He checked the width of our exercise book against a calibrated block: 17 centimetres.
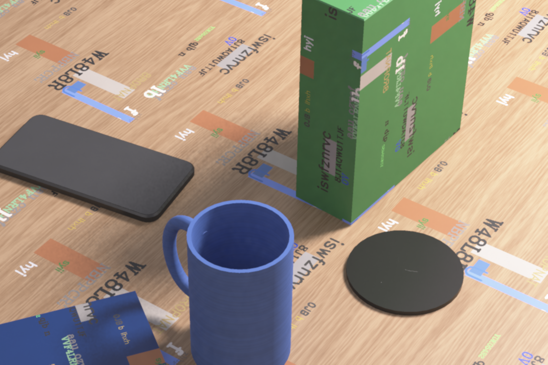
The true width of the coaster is 8.9 centimetres.
